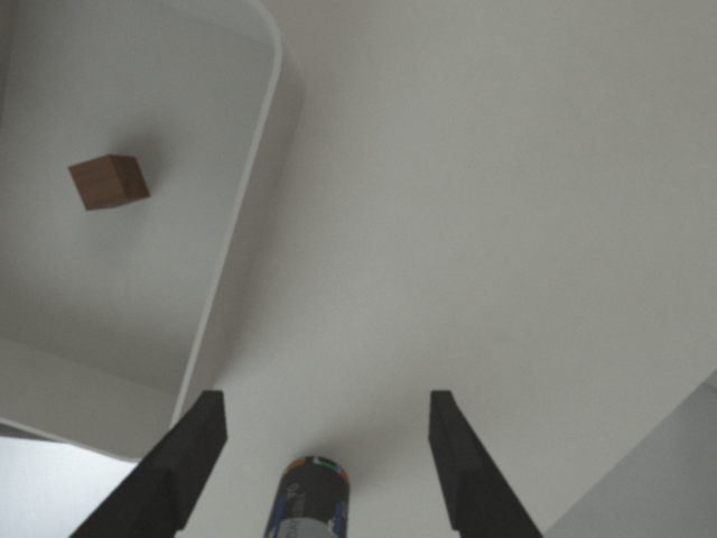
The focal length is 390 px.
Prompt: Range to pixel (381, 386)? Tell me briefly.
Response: That's 277 millimetres.

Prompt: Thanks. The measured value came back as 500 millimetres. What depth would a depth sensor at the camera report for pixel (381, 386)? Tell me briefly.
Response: That's 500 millimetres.

